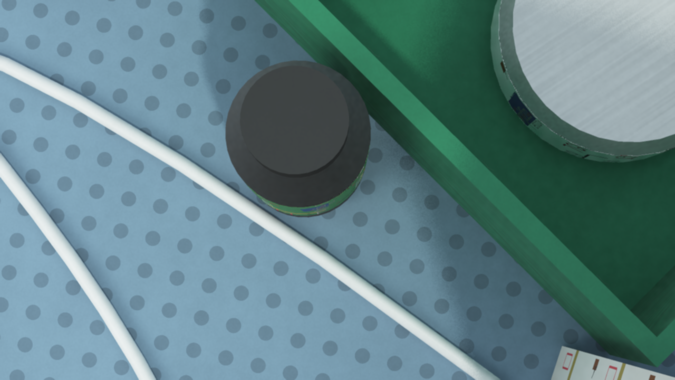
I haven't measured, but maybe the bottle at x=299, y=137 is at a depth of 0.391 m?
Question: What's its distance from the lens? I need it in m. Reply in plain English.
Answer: Along the camera's viewing axis, the bottle at x=299, y=137 is 0.393 m out.

